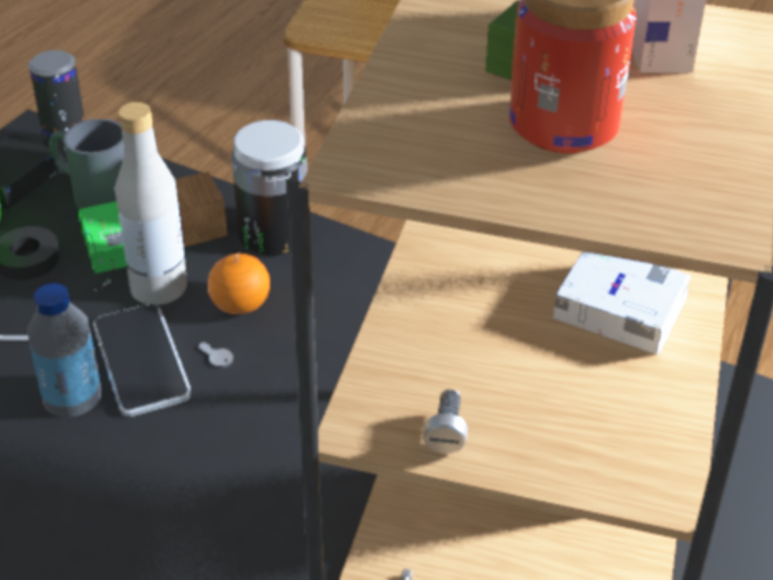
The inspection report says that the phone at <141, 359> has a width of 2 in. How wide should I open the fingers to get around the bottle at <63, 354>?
1.6 in
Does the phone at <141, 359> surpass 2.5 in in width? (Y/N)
N
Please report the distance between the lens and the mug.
42.1 in
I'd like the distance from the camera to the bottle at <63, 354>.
34.8 in
